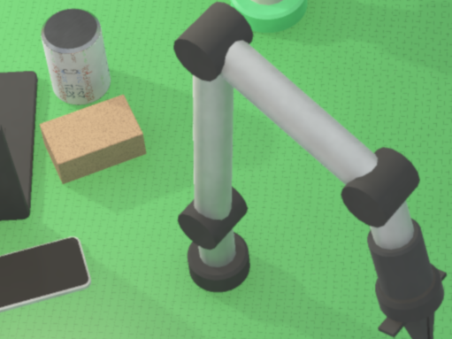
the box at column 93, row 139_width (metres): 0.08
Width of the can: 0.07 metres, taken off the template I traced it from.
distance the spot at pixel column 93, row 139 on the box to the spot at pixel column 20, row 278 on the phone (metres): 0.19
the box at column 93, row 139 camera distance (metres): 2.33
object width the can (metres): 0.07
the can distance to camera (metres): 2.34
